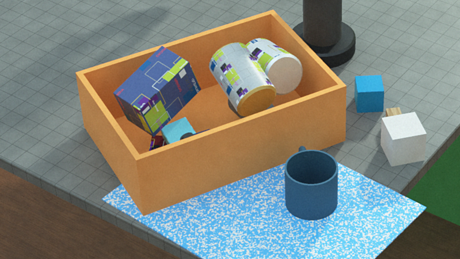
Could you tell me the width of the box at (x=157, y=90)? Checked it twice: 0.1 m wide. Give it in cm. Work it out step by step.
Physical size ≈ 10.0 cm (from the question)
No estimate is needed, so the answer is 10.0 cm.
